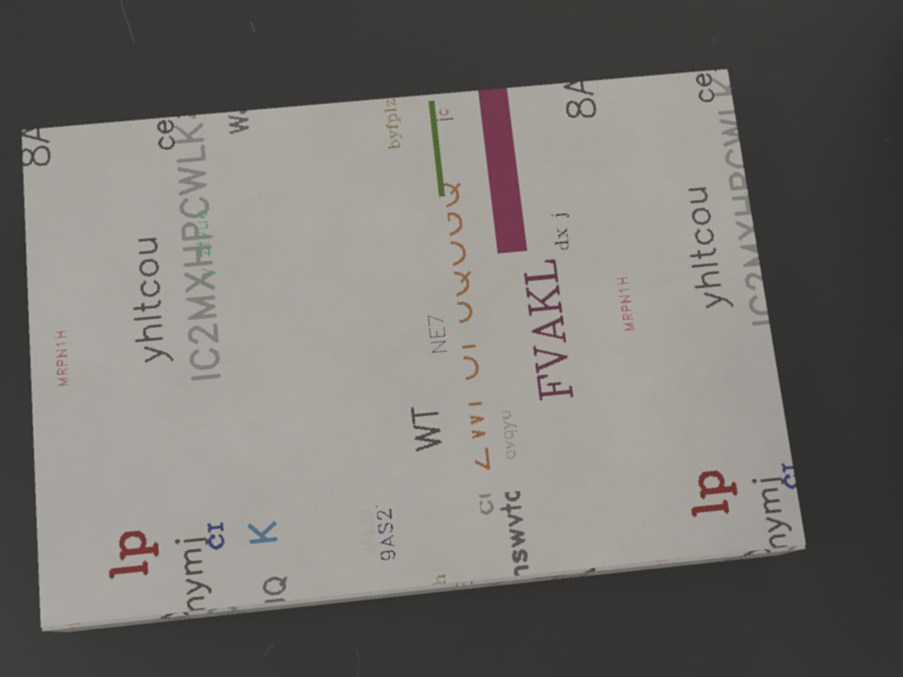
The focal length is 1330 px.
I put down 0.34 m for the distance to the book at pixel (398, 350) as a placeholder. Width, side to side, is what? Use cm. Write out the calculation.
Depth ≈ 38.1 cm
Edge pixels: (380, 100), (423, 592)
Apparent size = √((423 - 380)² + (592 - 100)²) = 494 px
True size = depth × apparent size / focal length = 38.1 × 494 / 1330 = 14.2 cm
